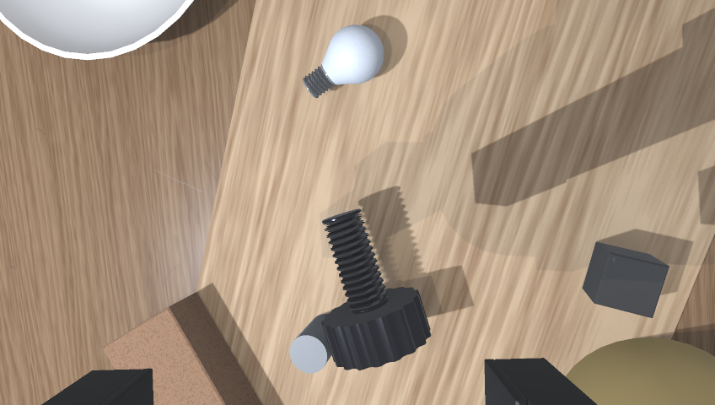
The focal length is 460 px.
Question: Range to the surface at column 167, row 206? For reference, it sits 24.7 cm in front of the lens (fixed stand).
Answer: It's 24.7 cm away.

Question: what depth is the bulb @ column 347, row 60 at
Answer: The depth is 18.9 cm.

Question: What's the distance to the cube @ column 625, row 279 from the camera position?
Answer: The camera is 17.6 cm from the cube @ column 625, row 279.

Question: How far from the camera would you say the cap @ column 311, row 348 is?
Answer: 20.4 cm.

